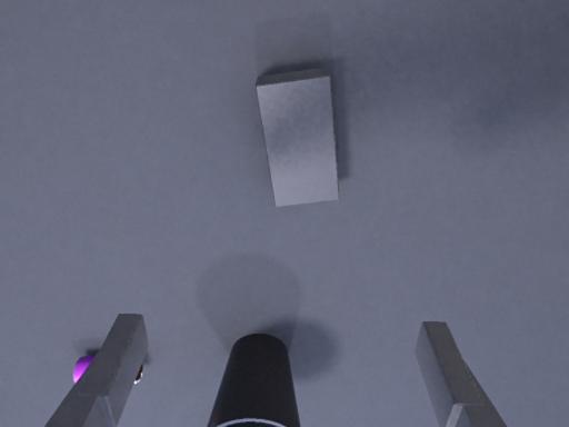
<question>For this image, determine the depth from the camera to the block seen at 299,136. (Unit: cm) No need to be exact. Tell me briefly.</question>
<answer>I'd say 24 cm.</answer>
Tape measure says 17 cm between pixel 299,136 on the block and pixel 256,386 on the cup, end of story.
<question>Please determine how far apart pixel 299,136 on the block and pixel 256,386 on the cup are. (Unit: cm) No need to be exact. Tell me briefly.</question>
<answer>No need to estimate: it's 17 cm.</answer>
